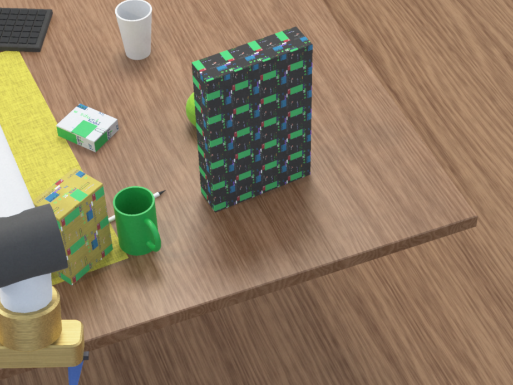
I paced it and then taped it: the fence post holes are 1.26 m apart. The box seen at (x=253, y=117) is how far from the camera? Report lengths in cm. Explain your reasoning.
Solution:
True size ≈ 20.6 cm
Endpoints: (196, 123), (311, 115)
Apparent size = √((311 − 196)² + (123 − 115)²) = 115 px
Focal length ≈ 1180 px
Depth = focal length × true size ÷ apparent size = 1180 × 20.6 ÷ 115 = 211.4 cm
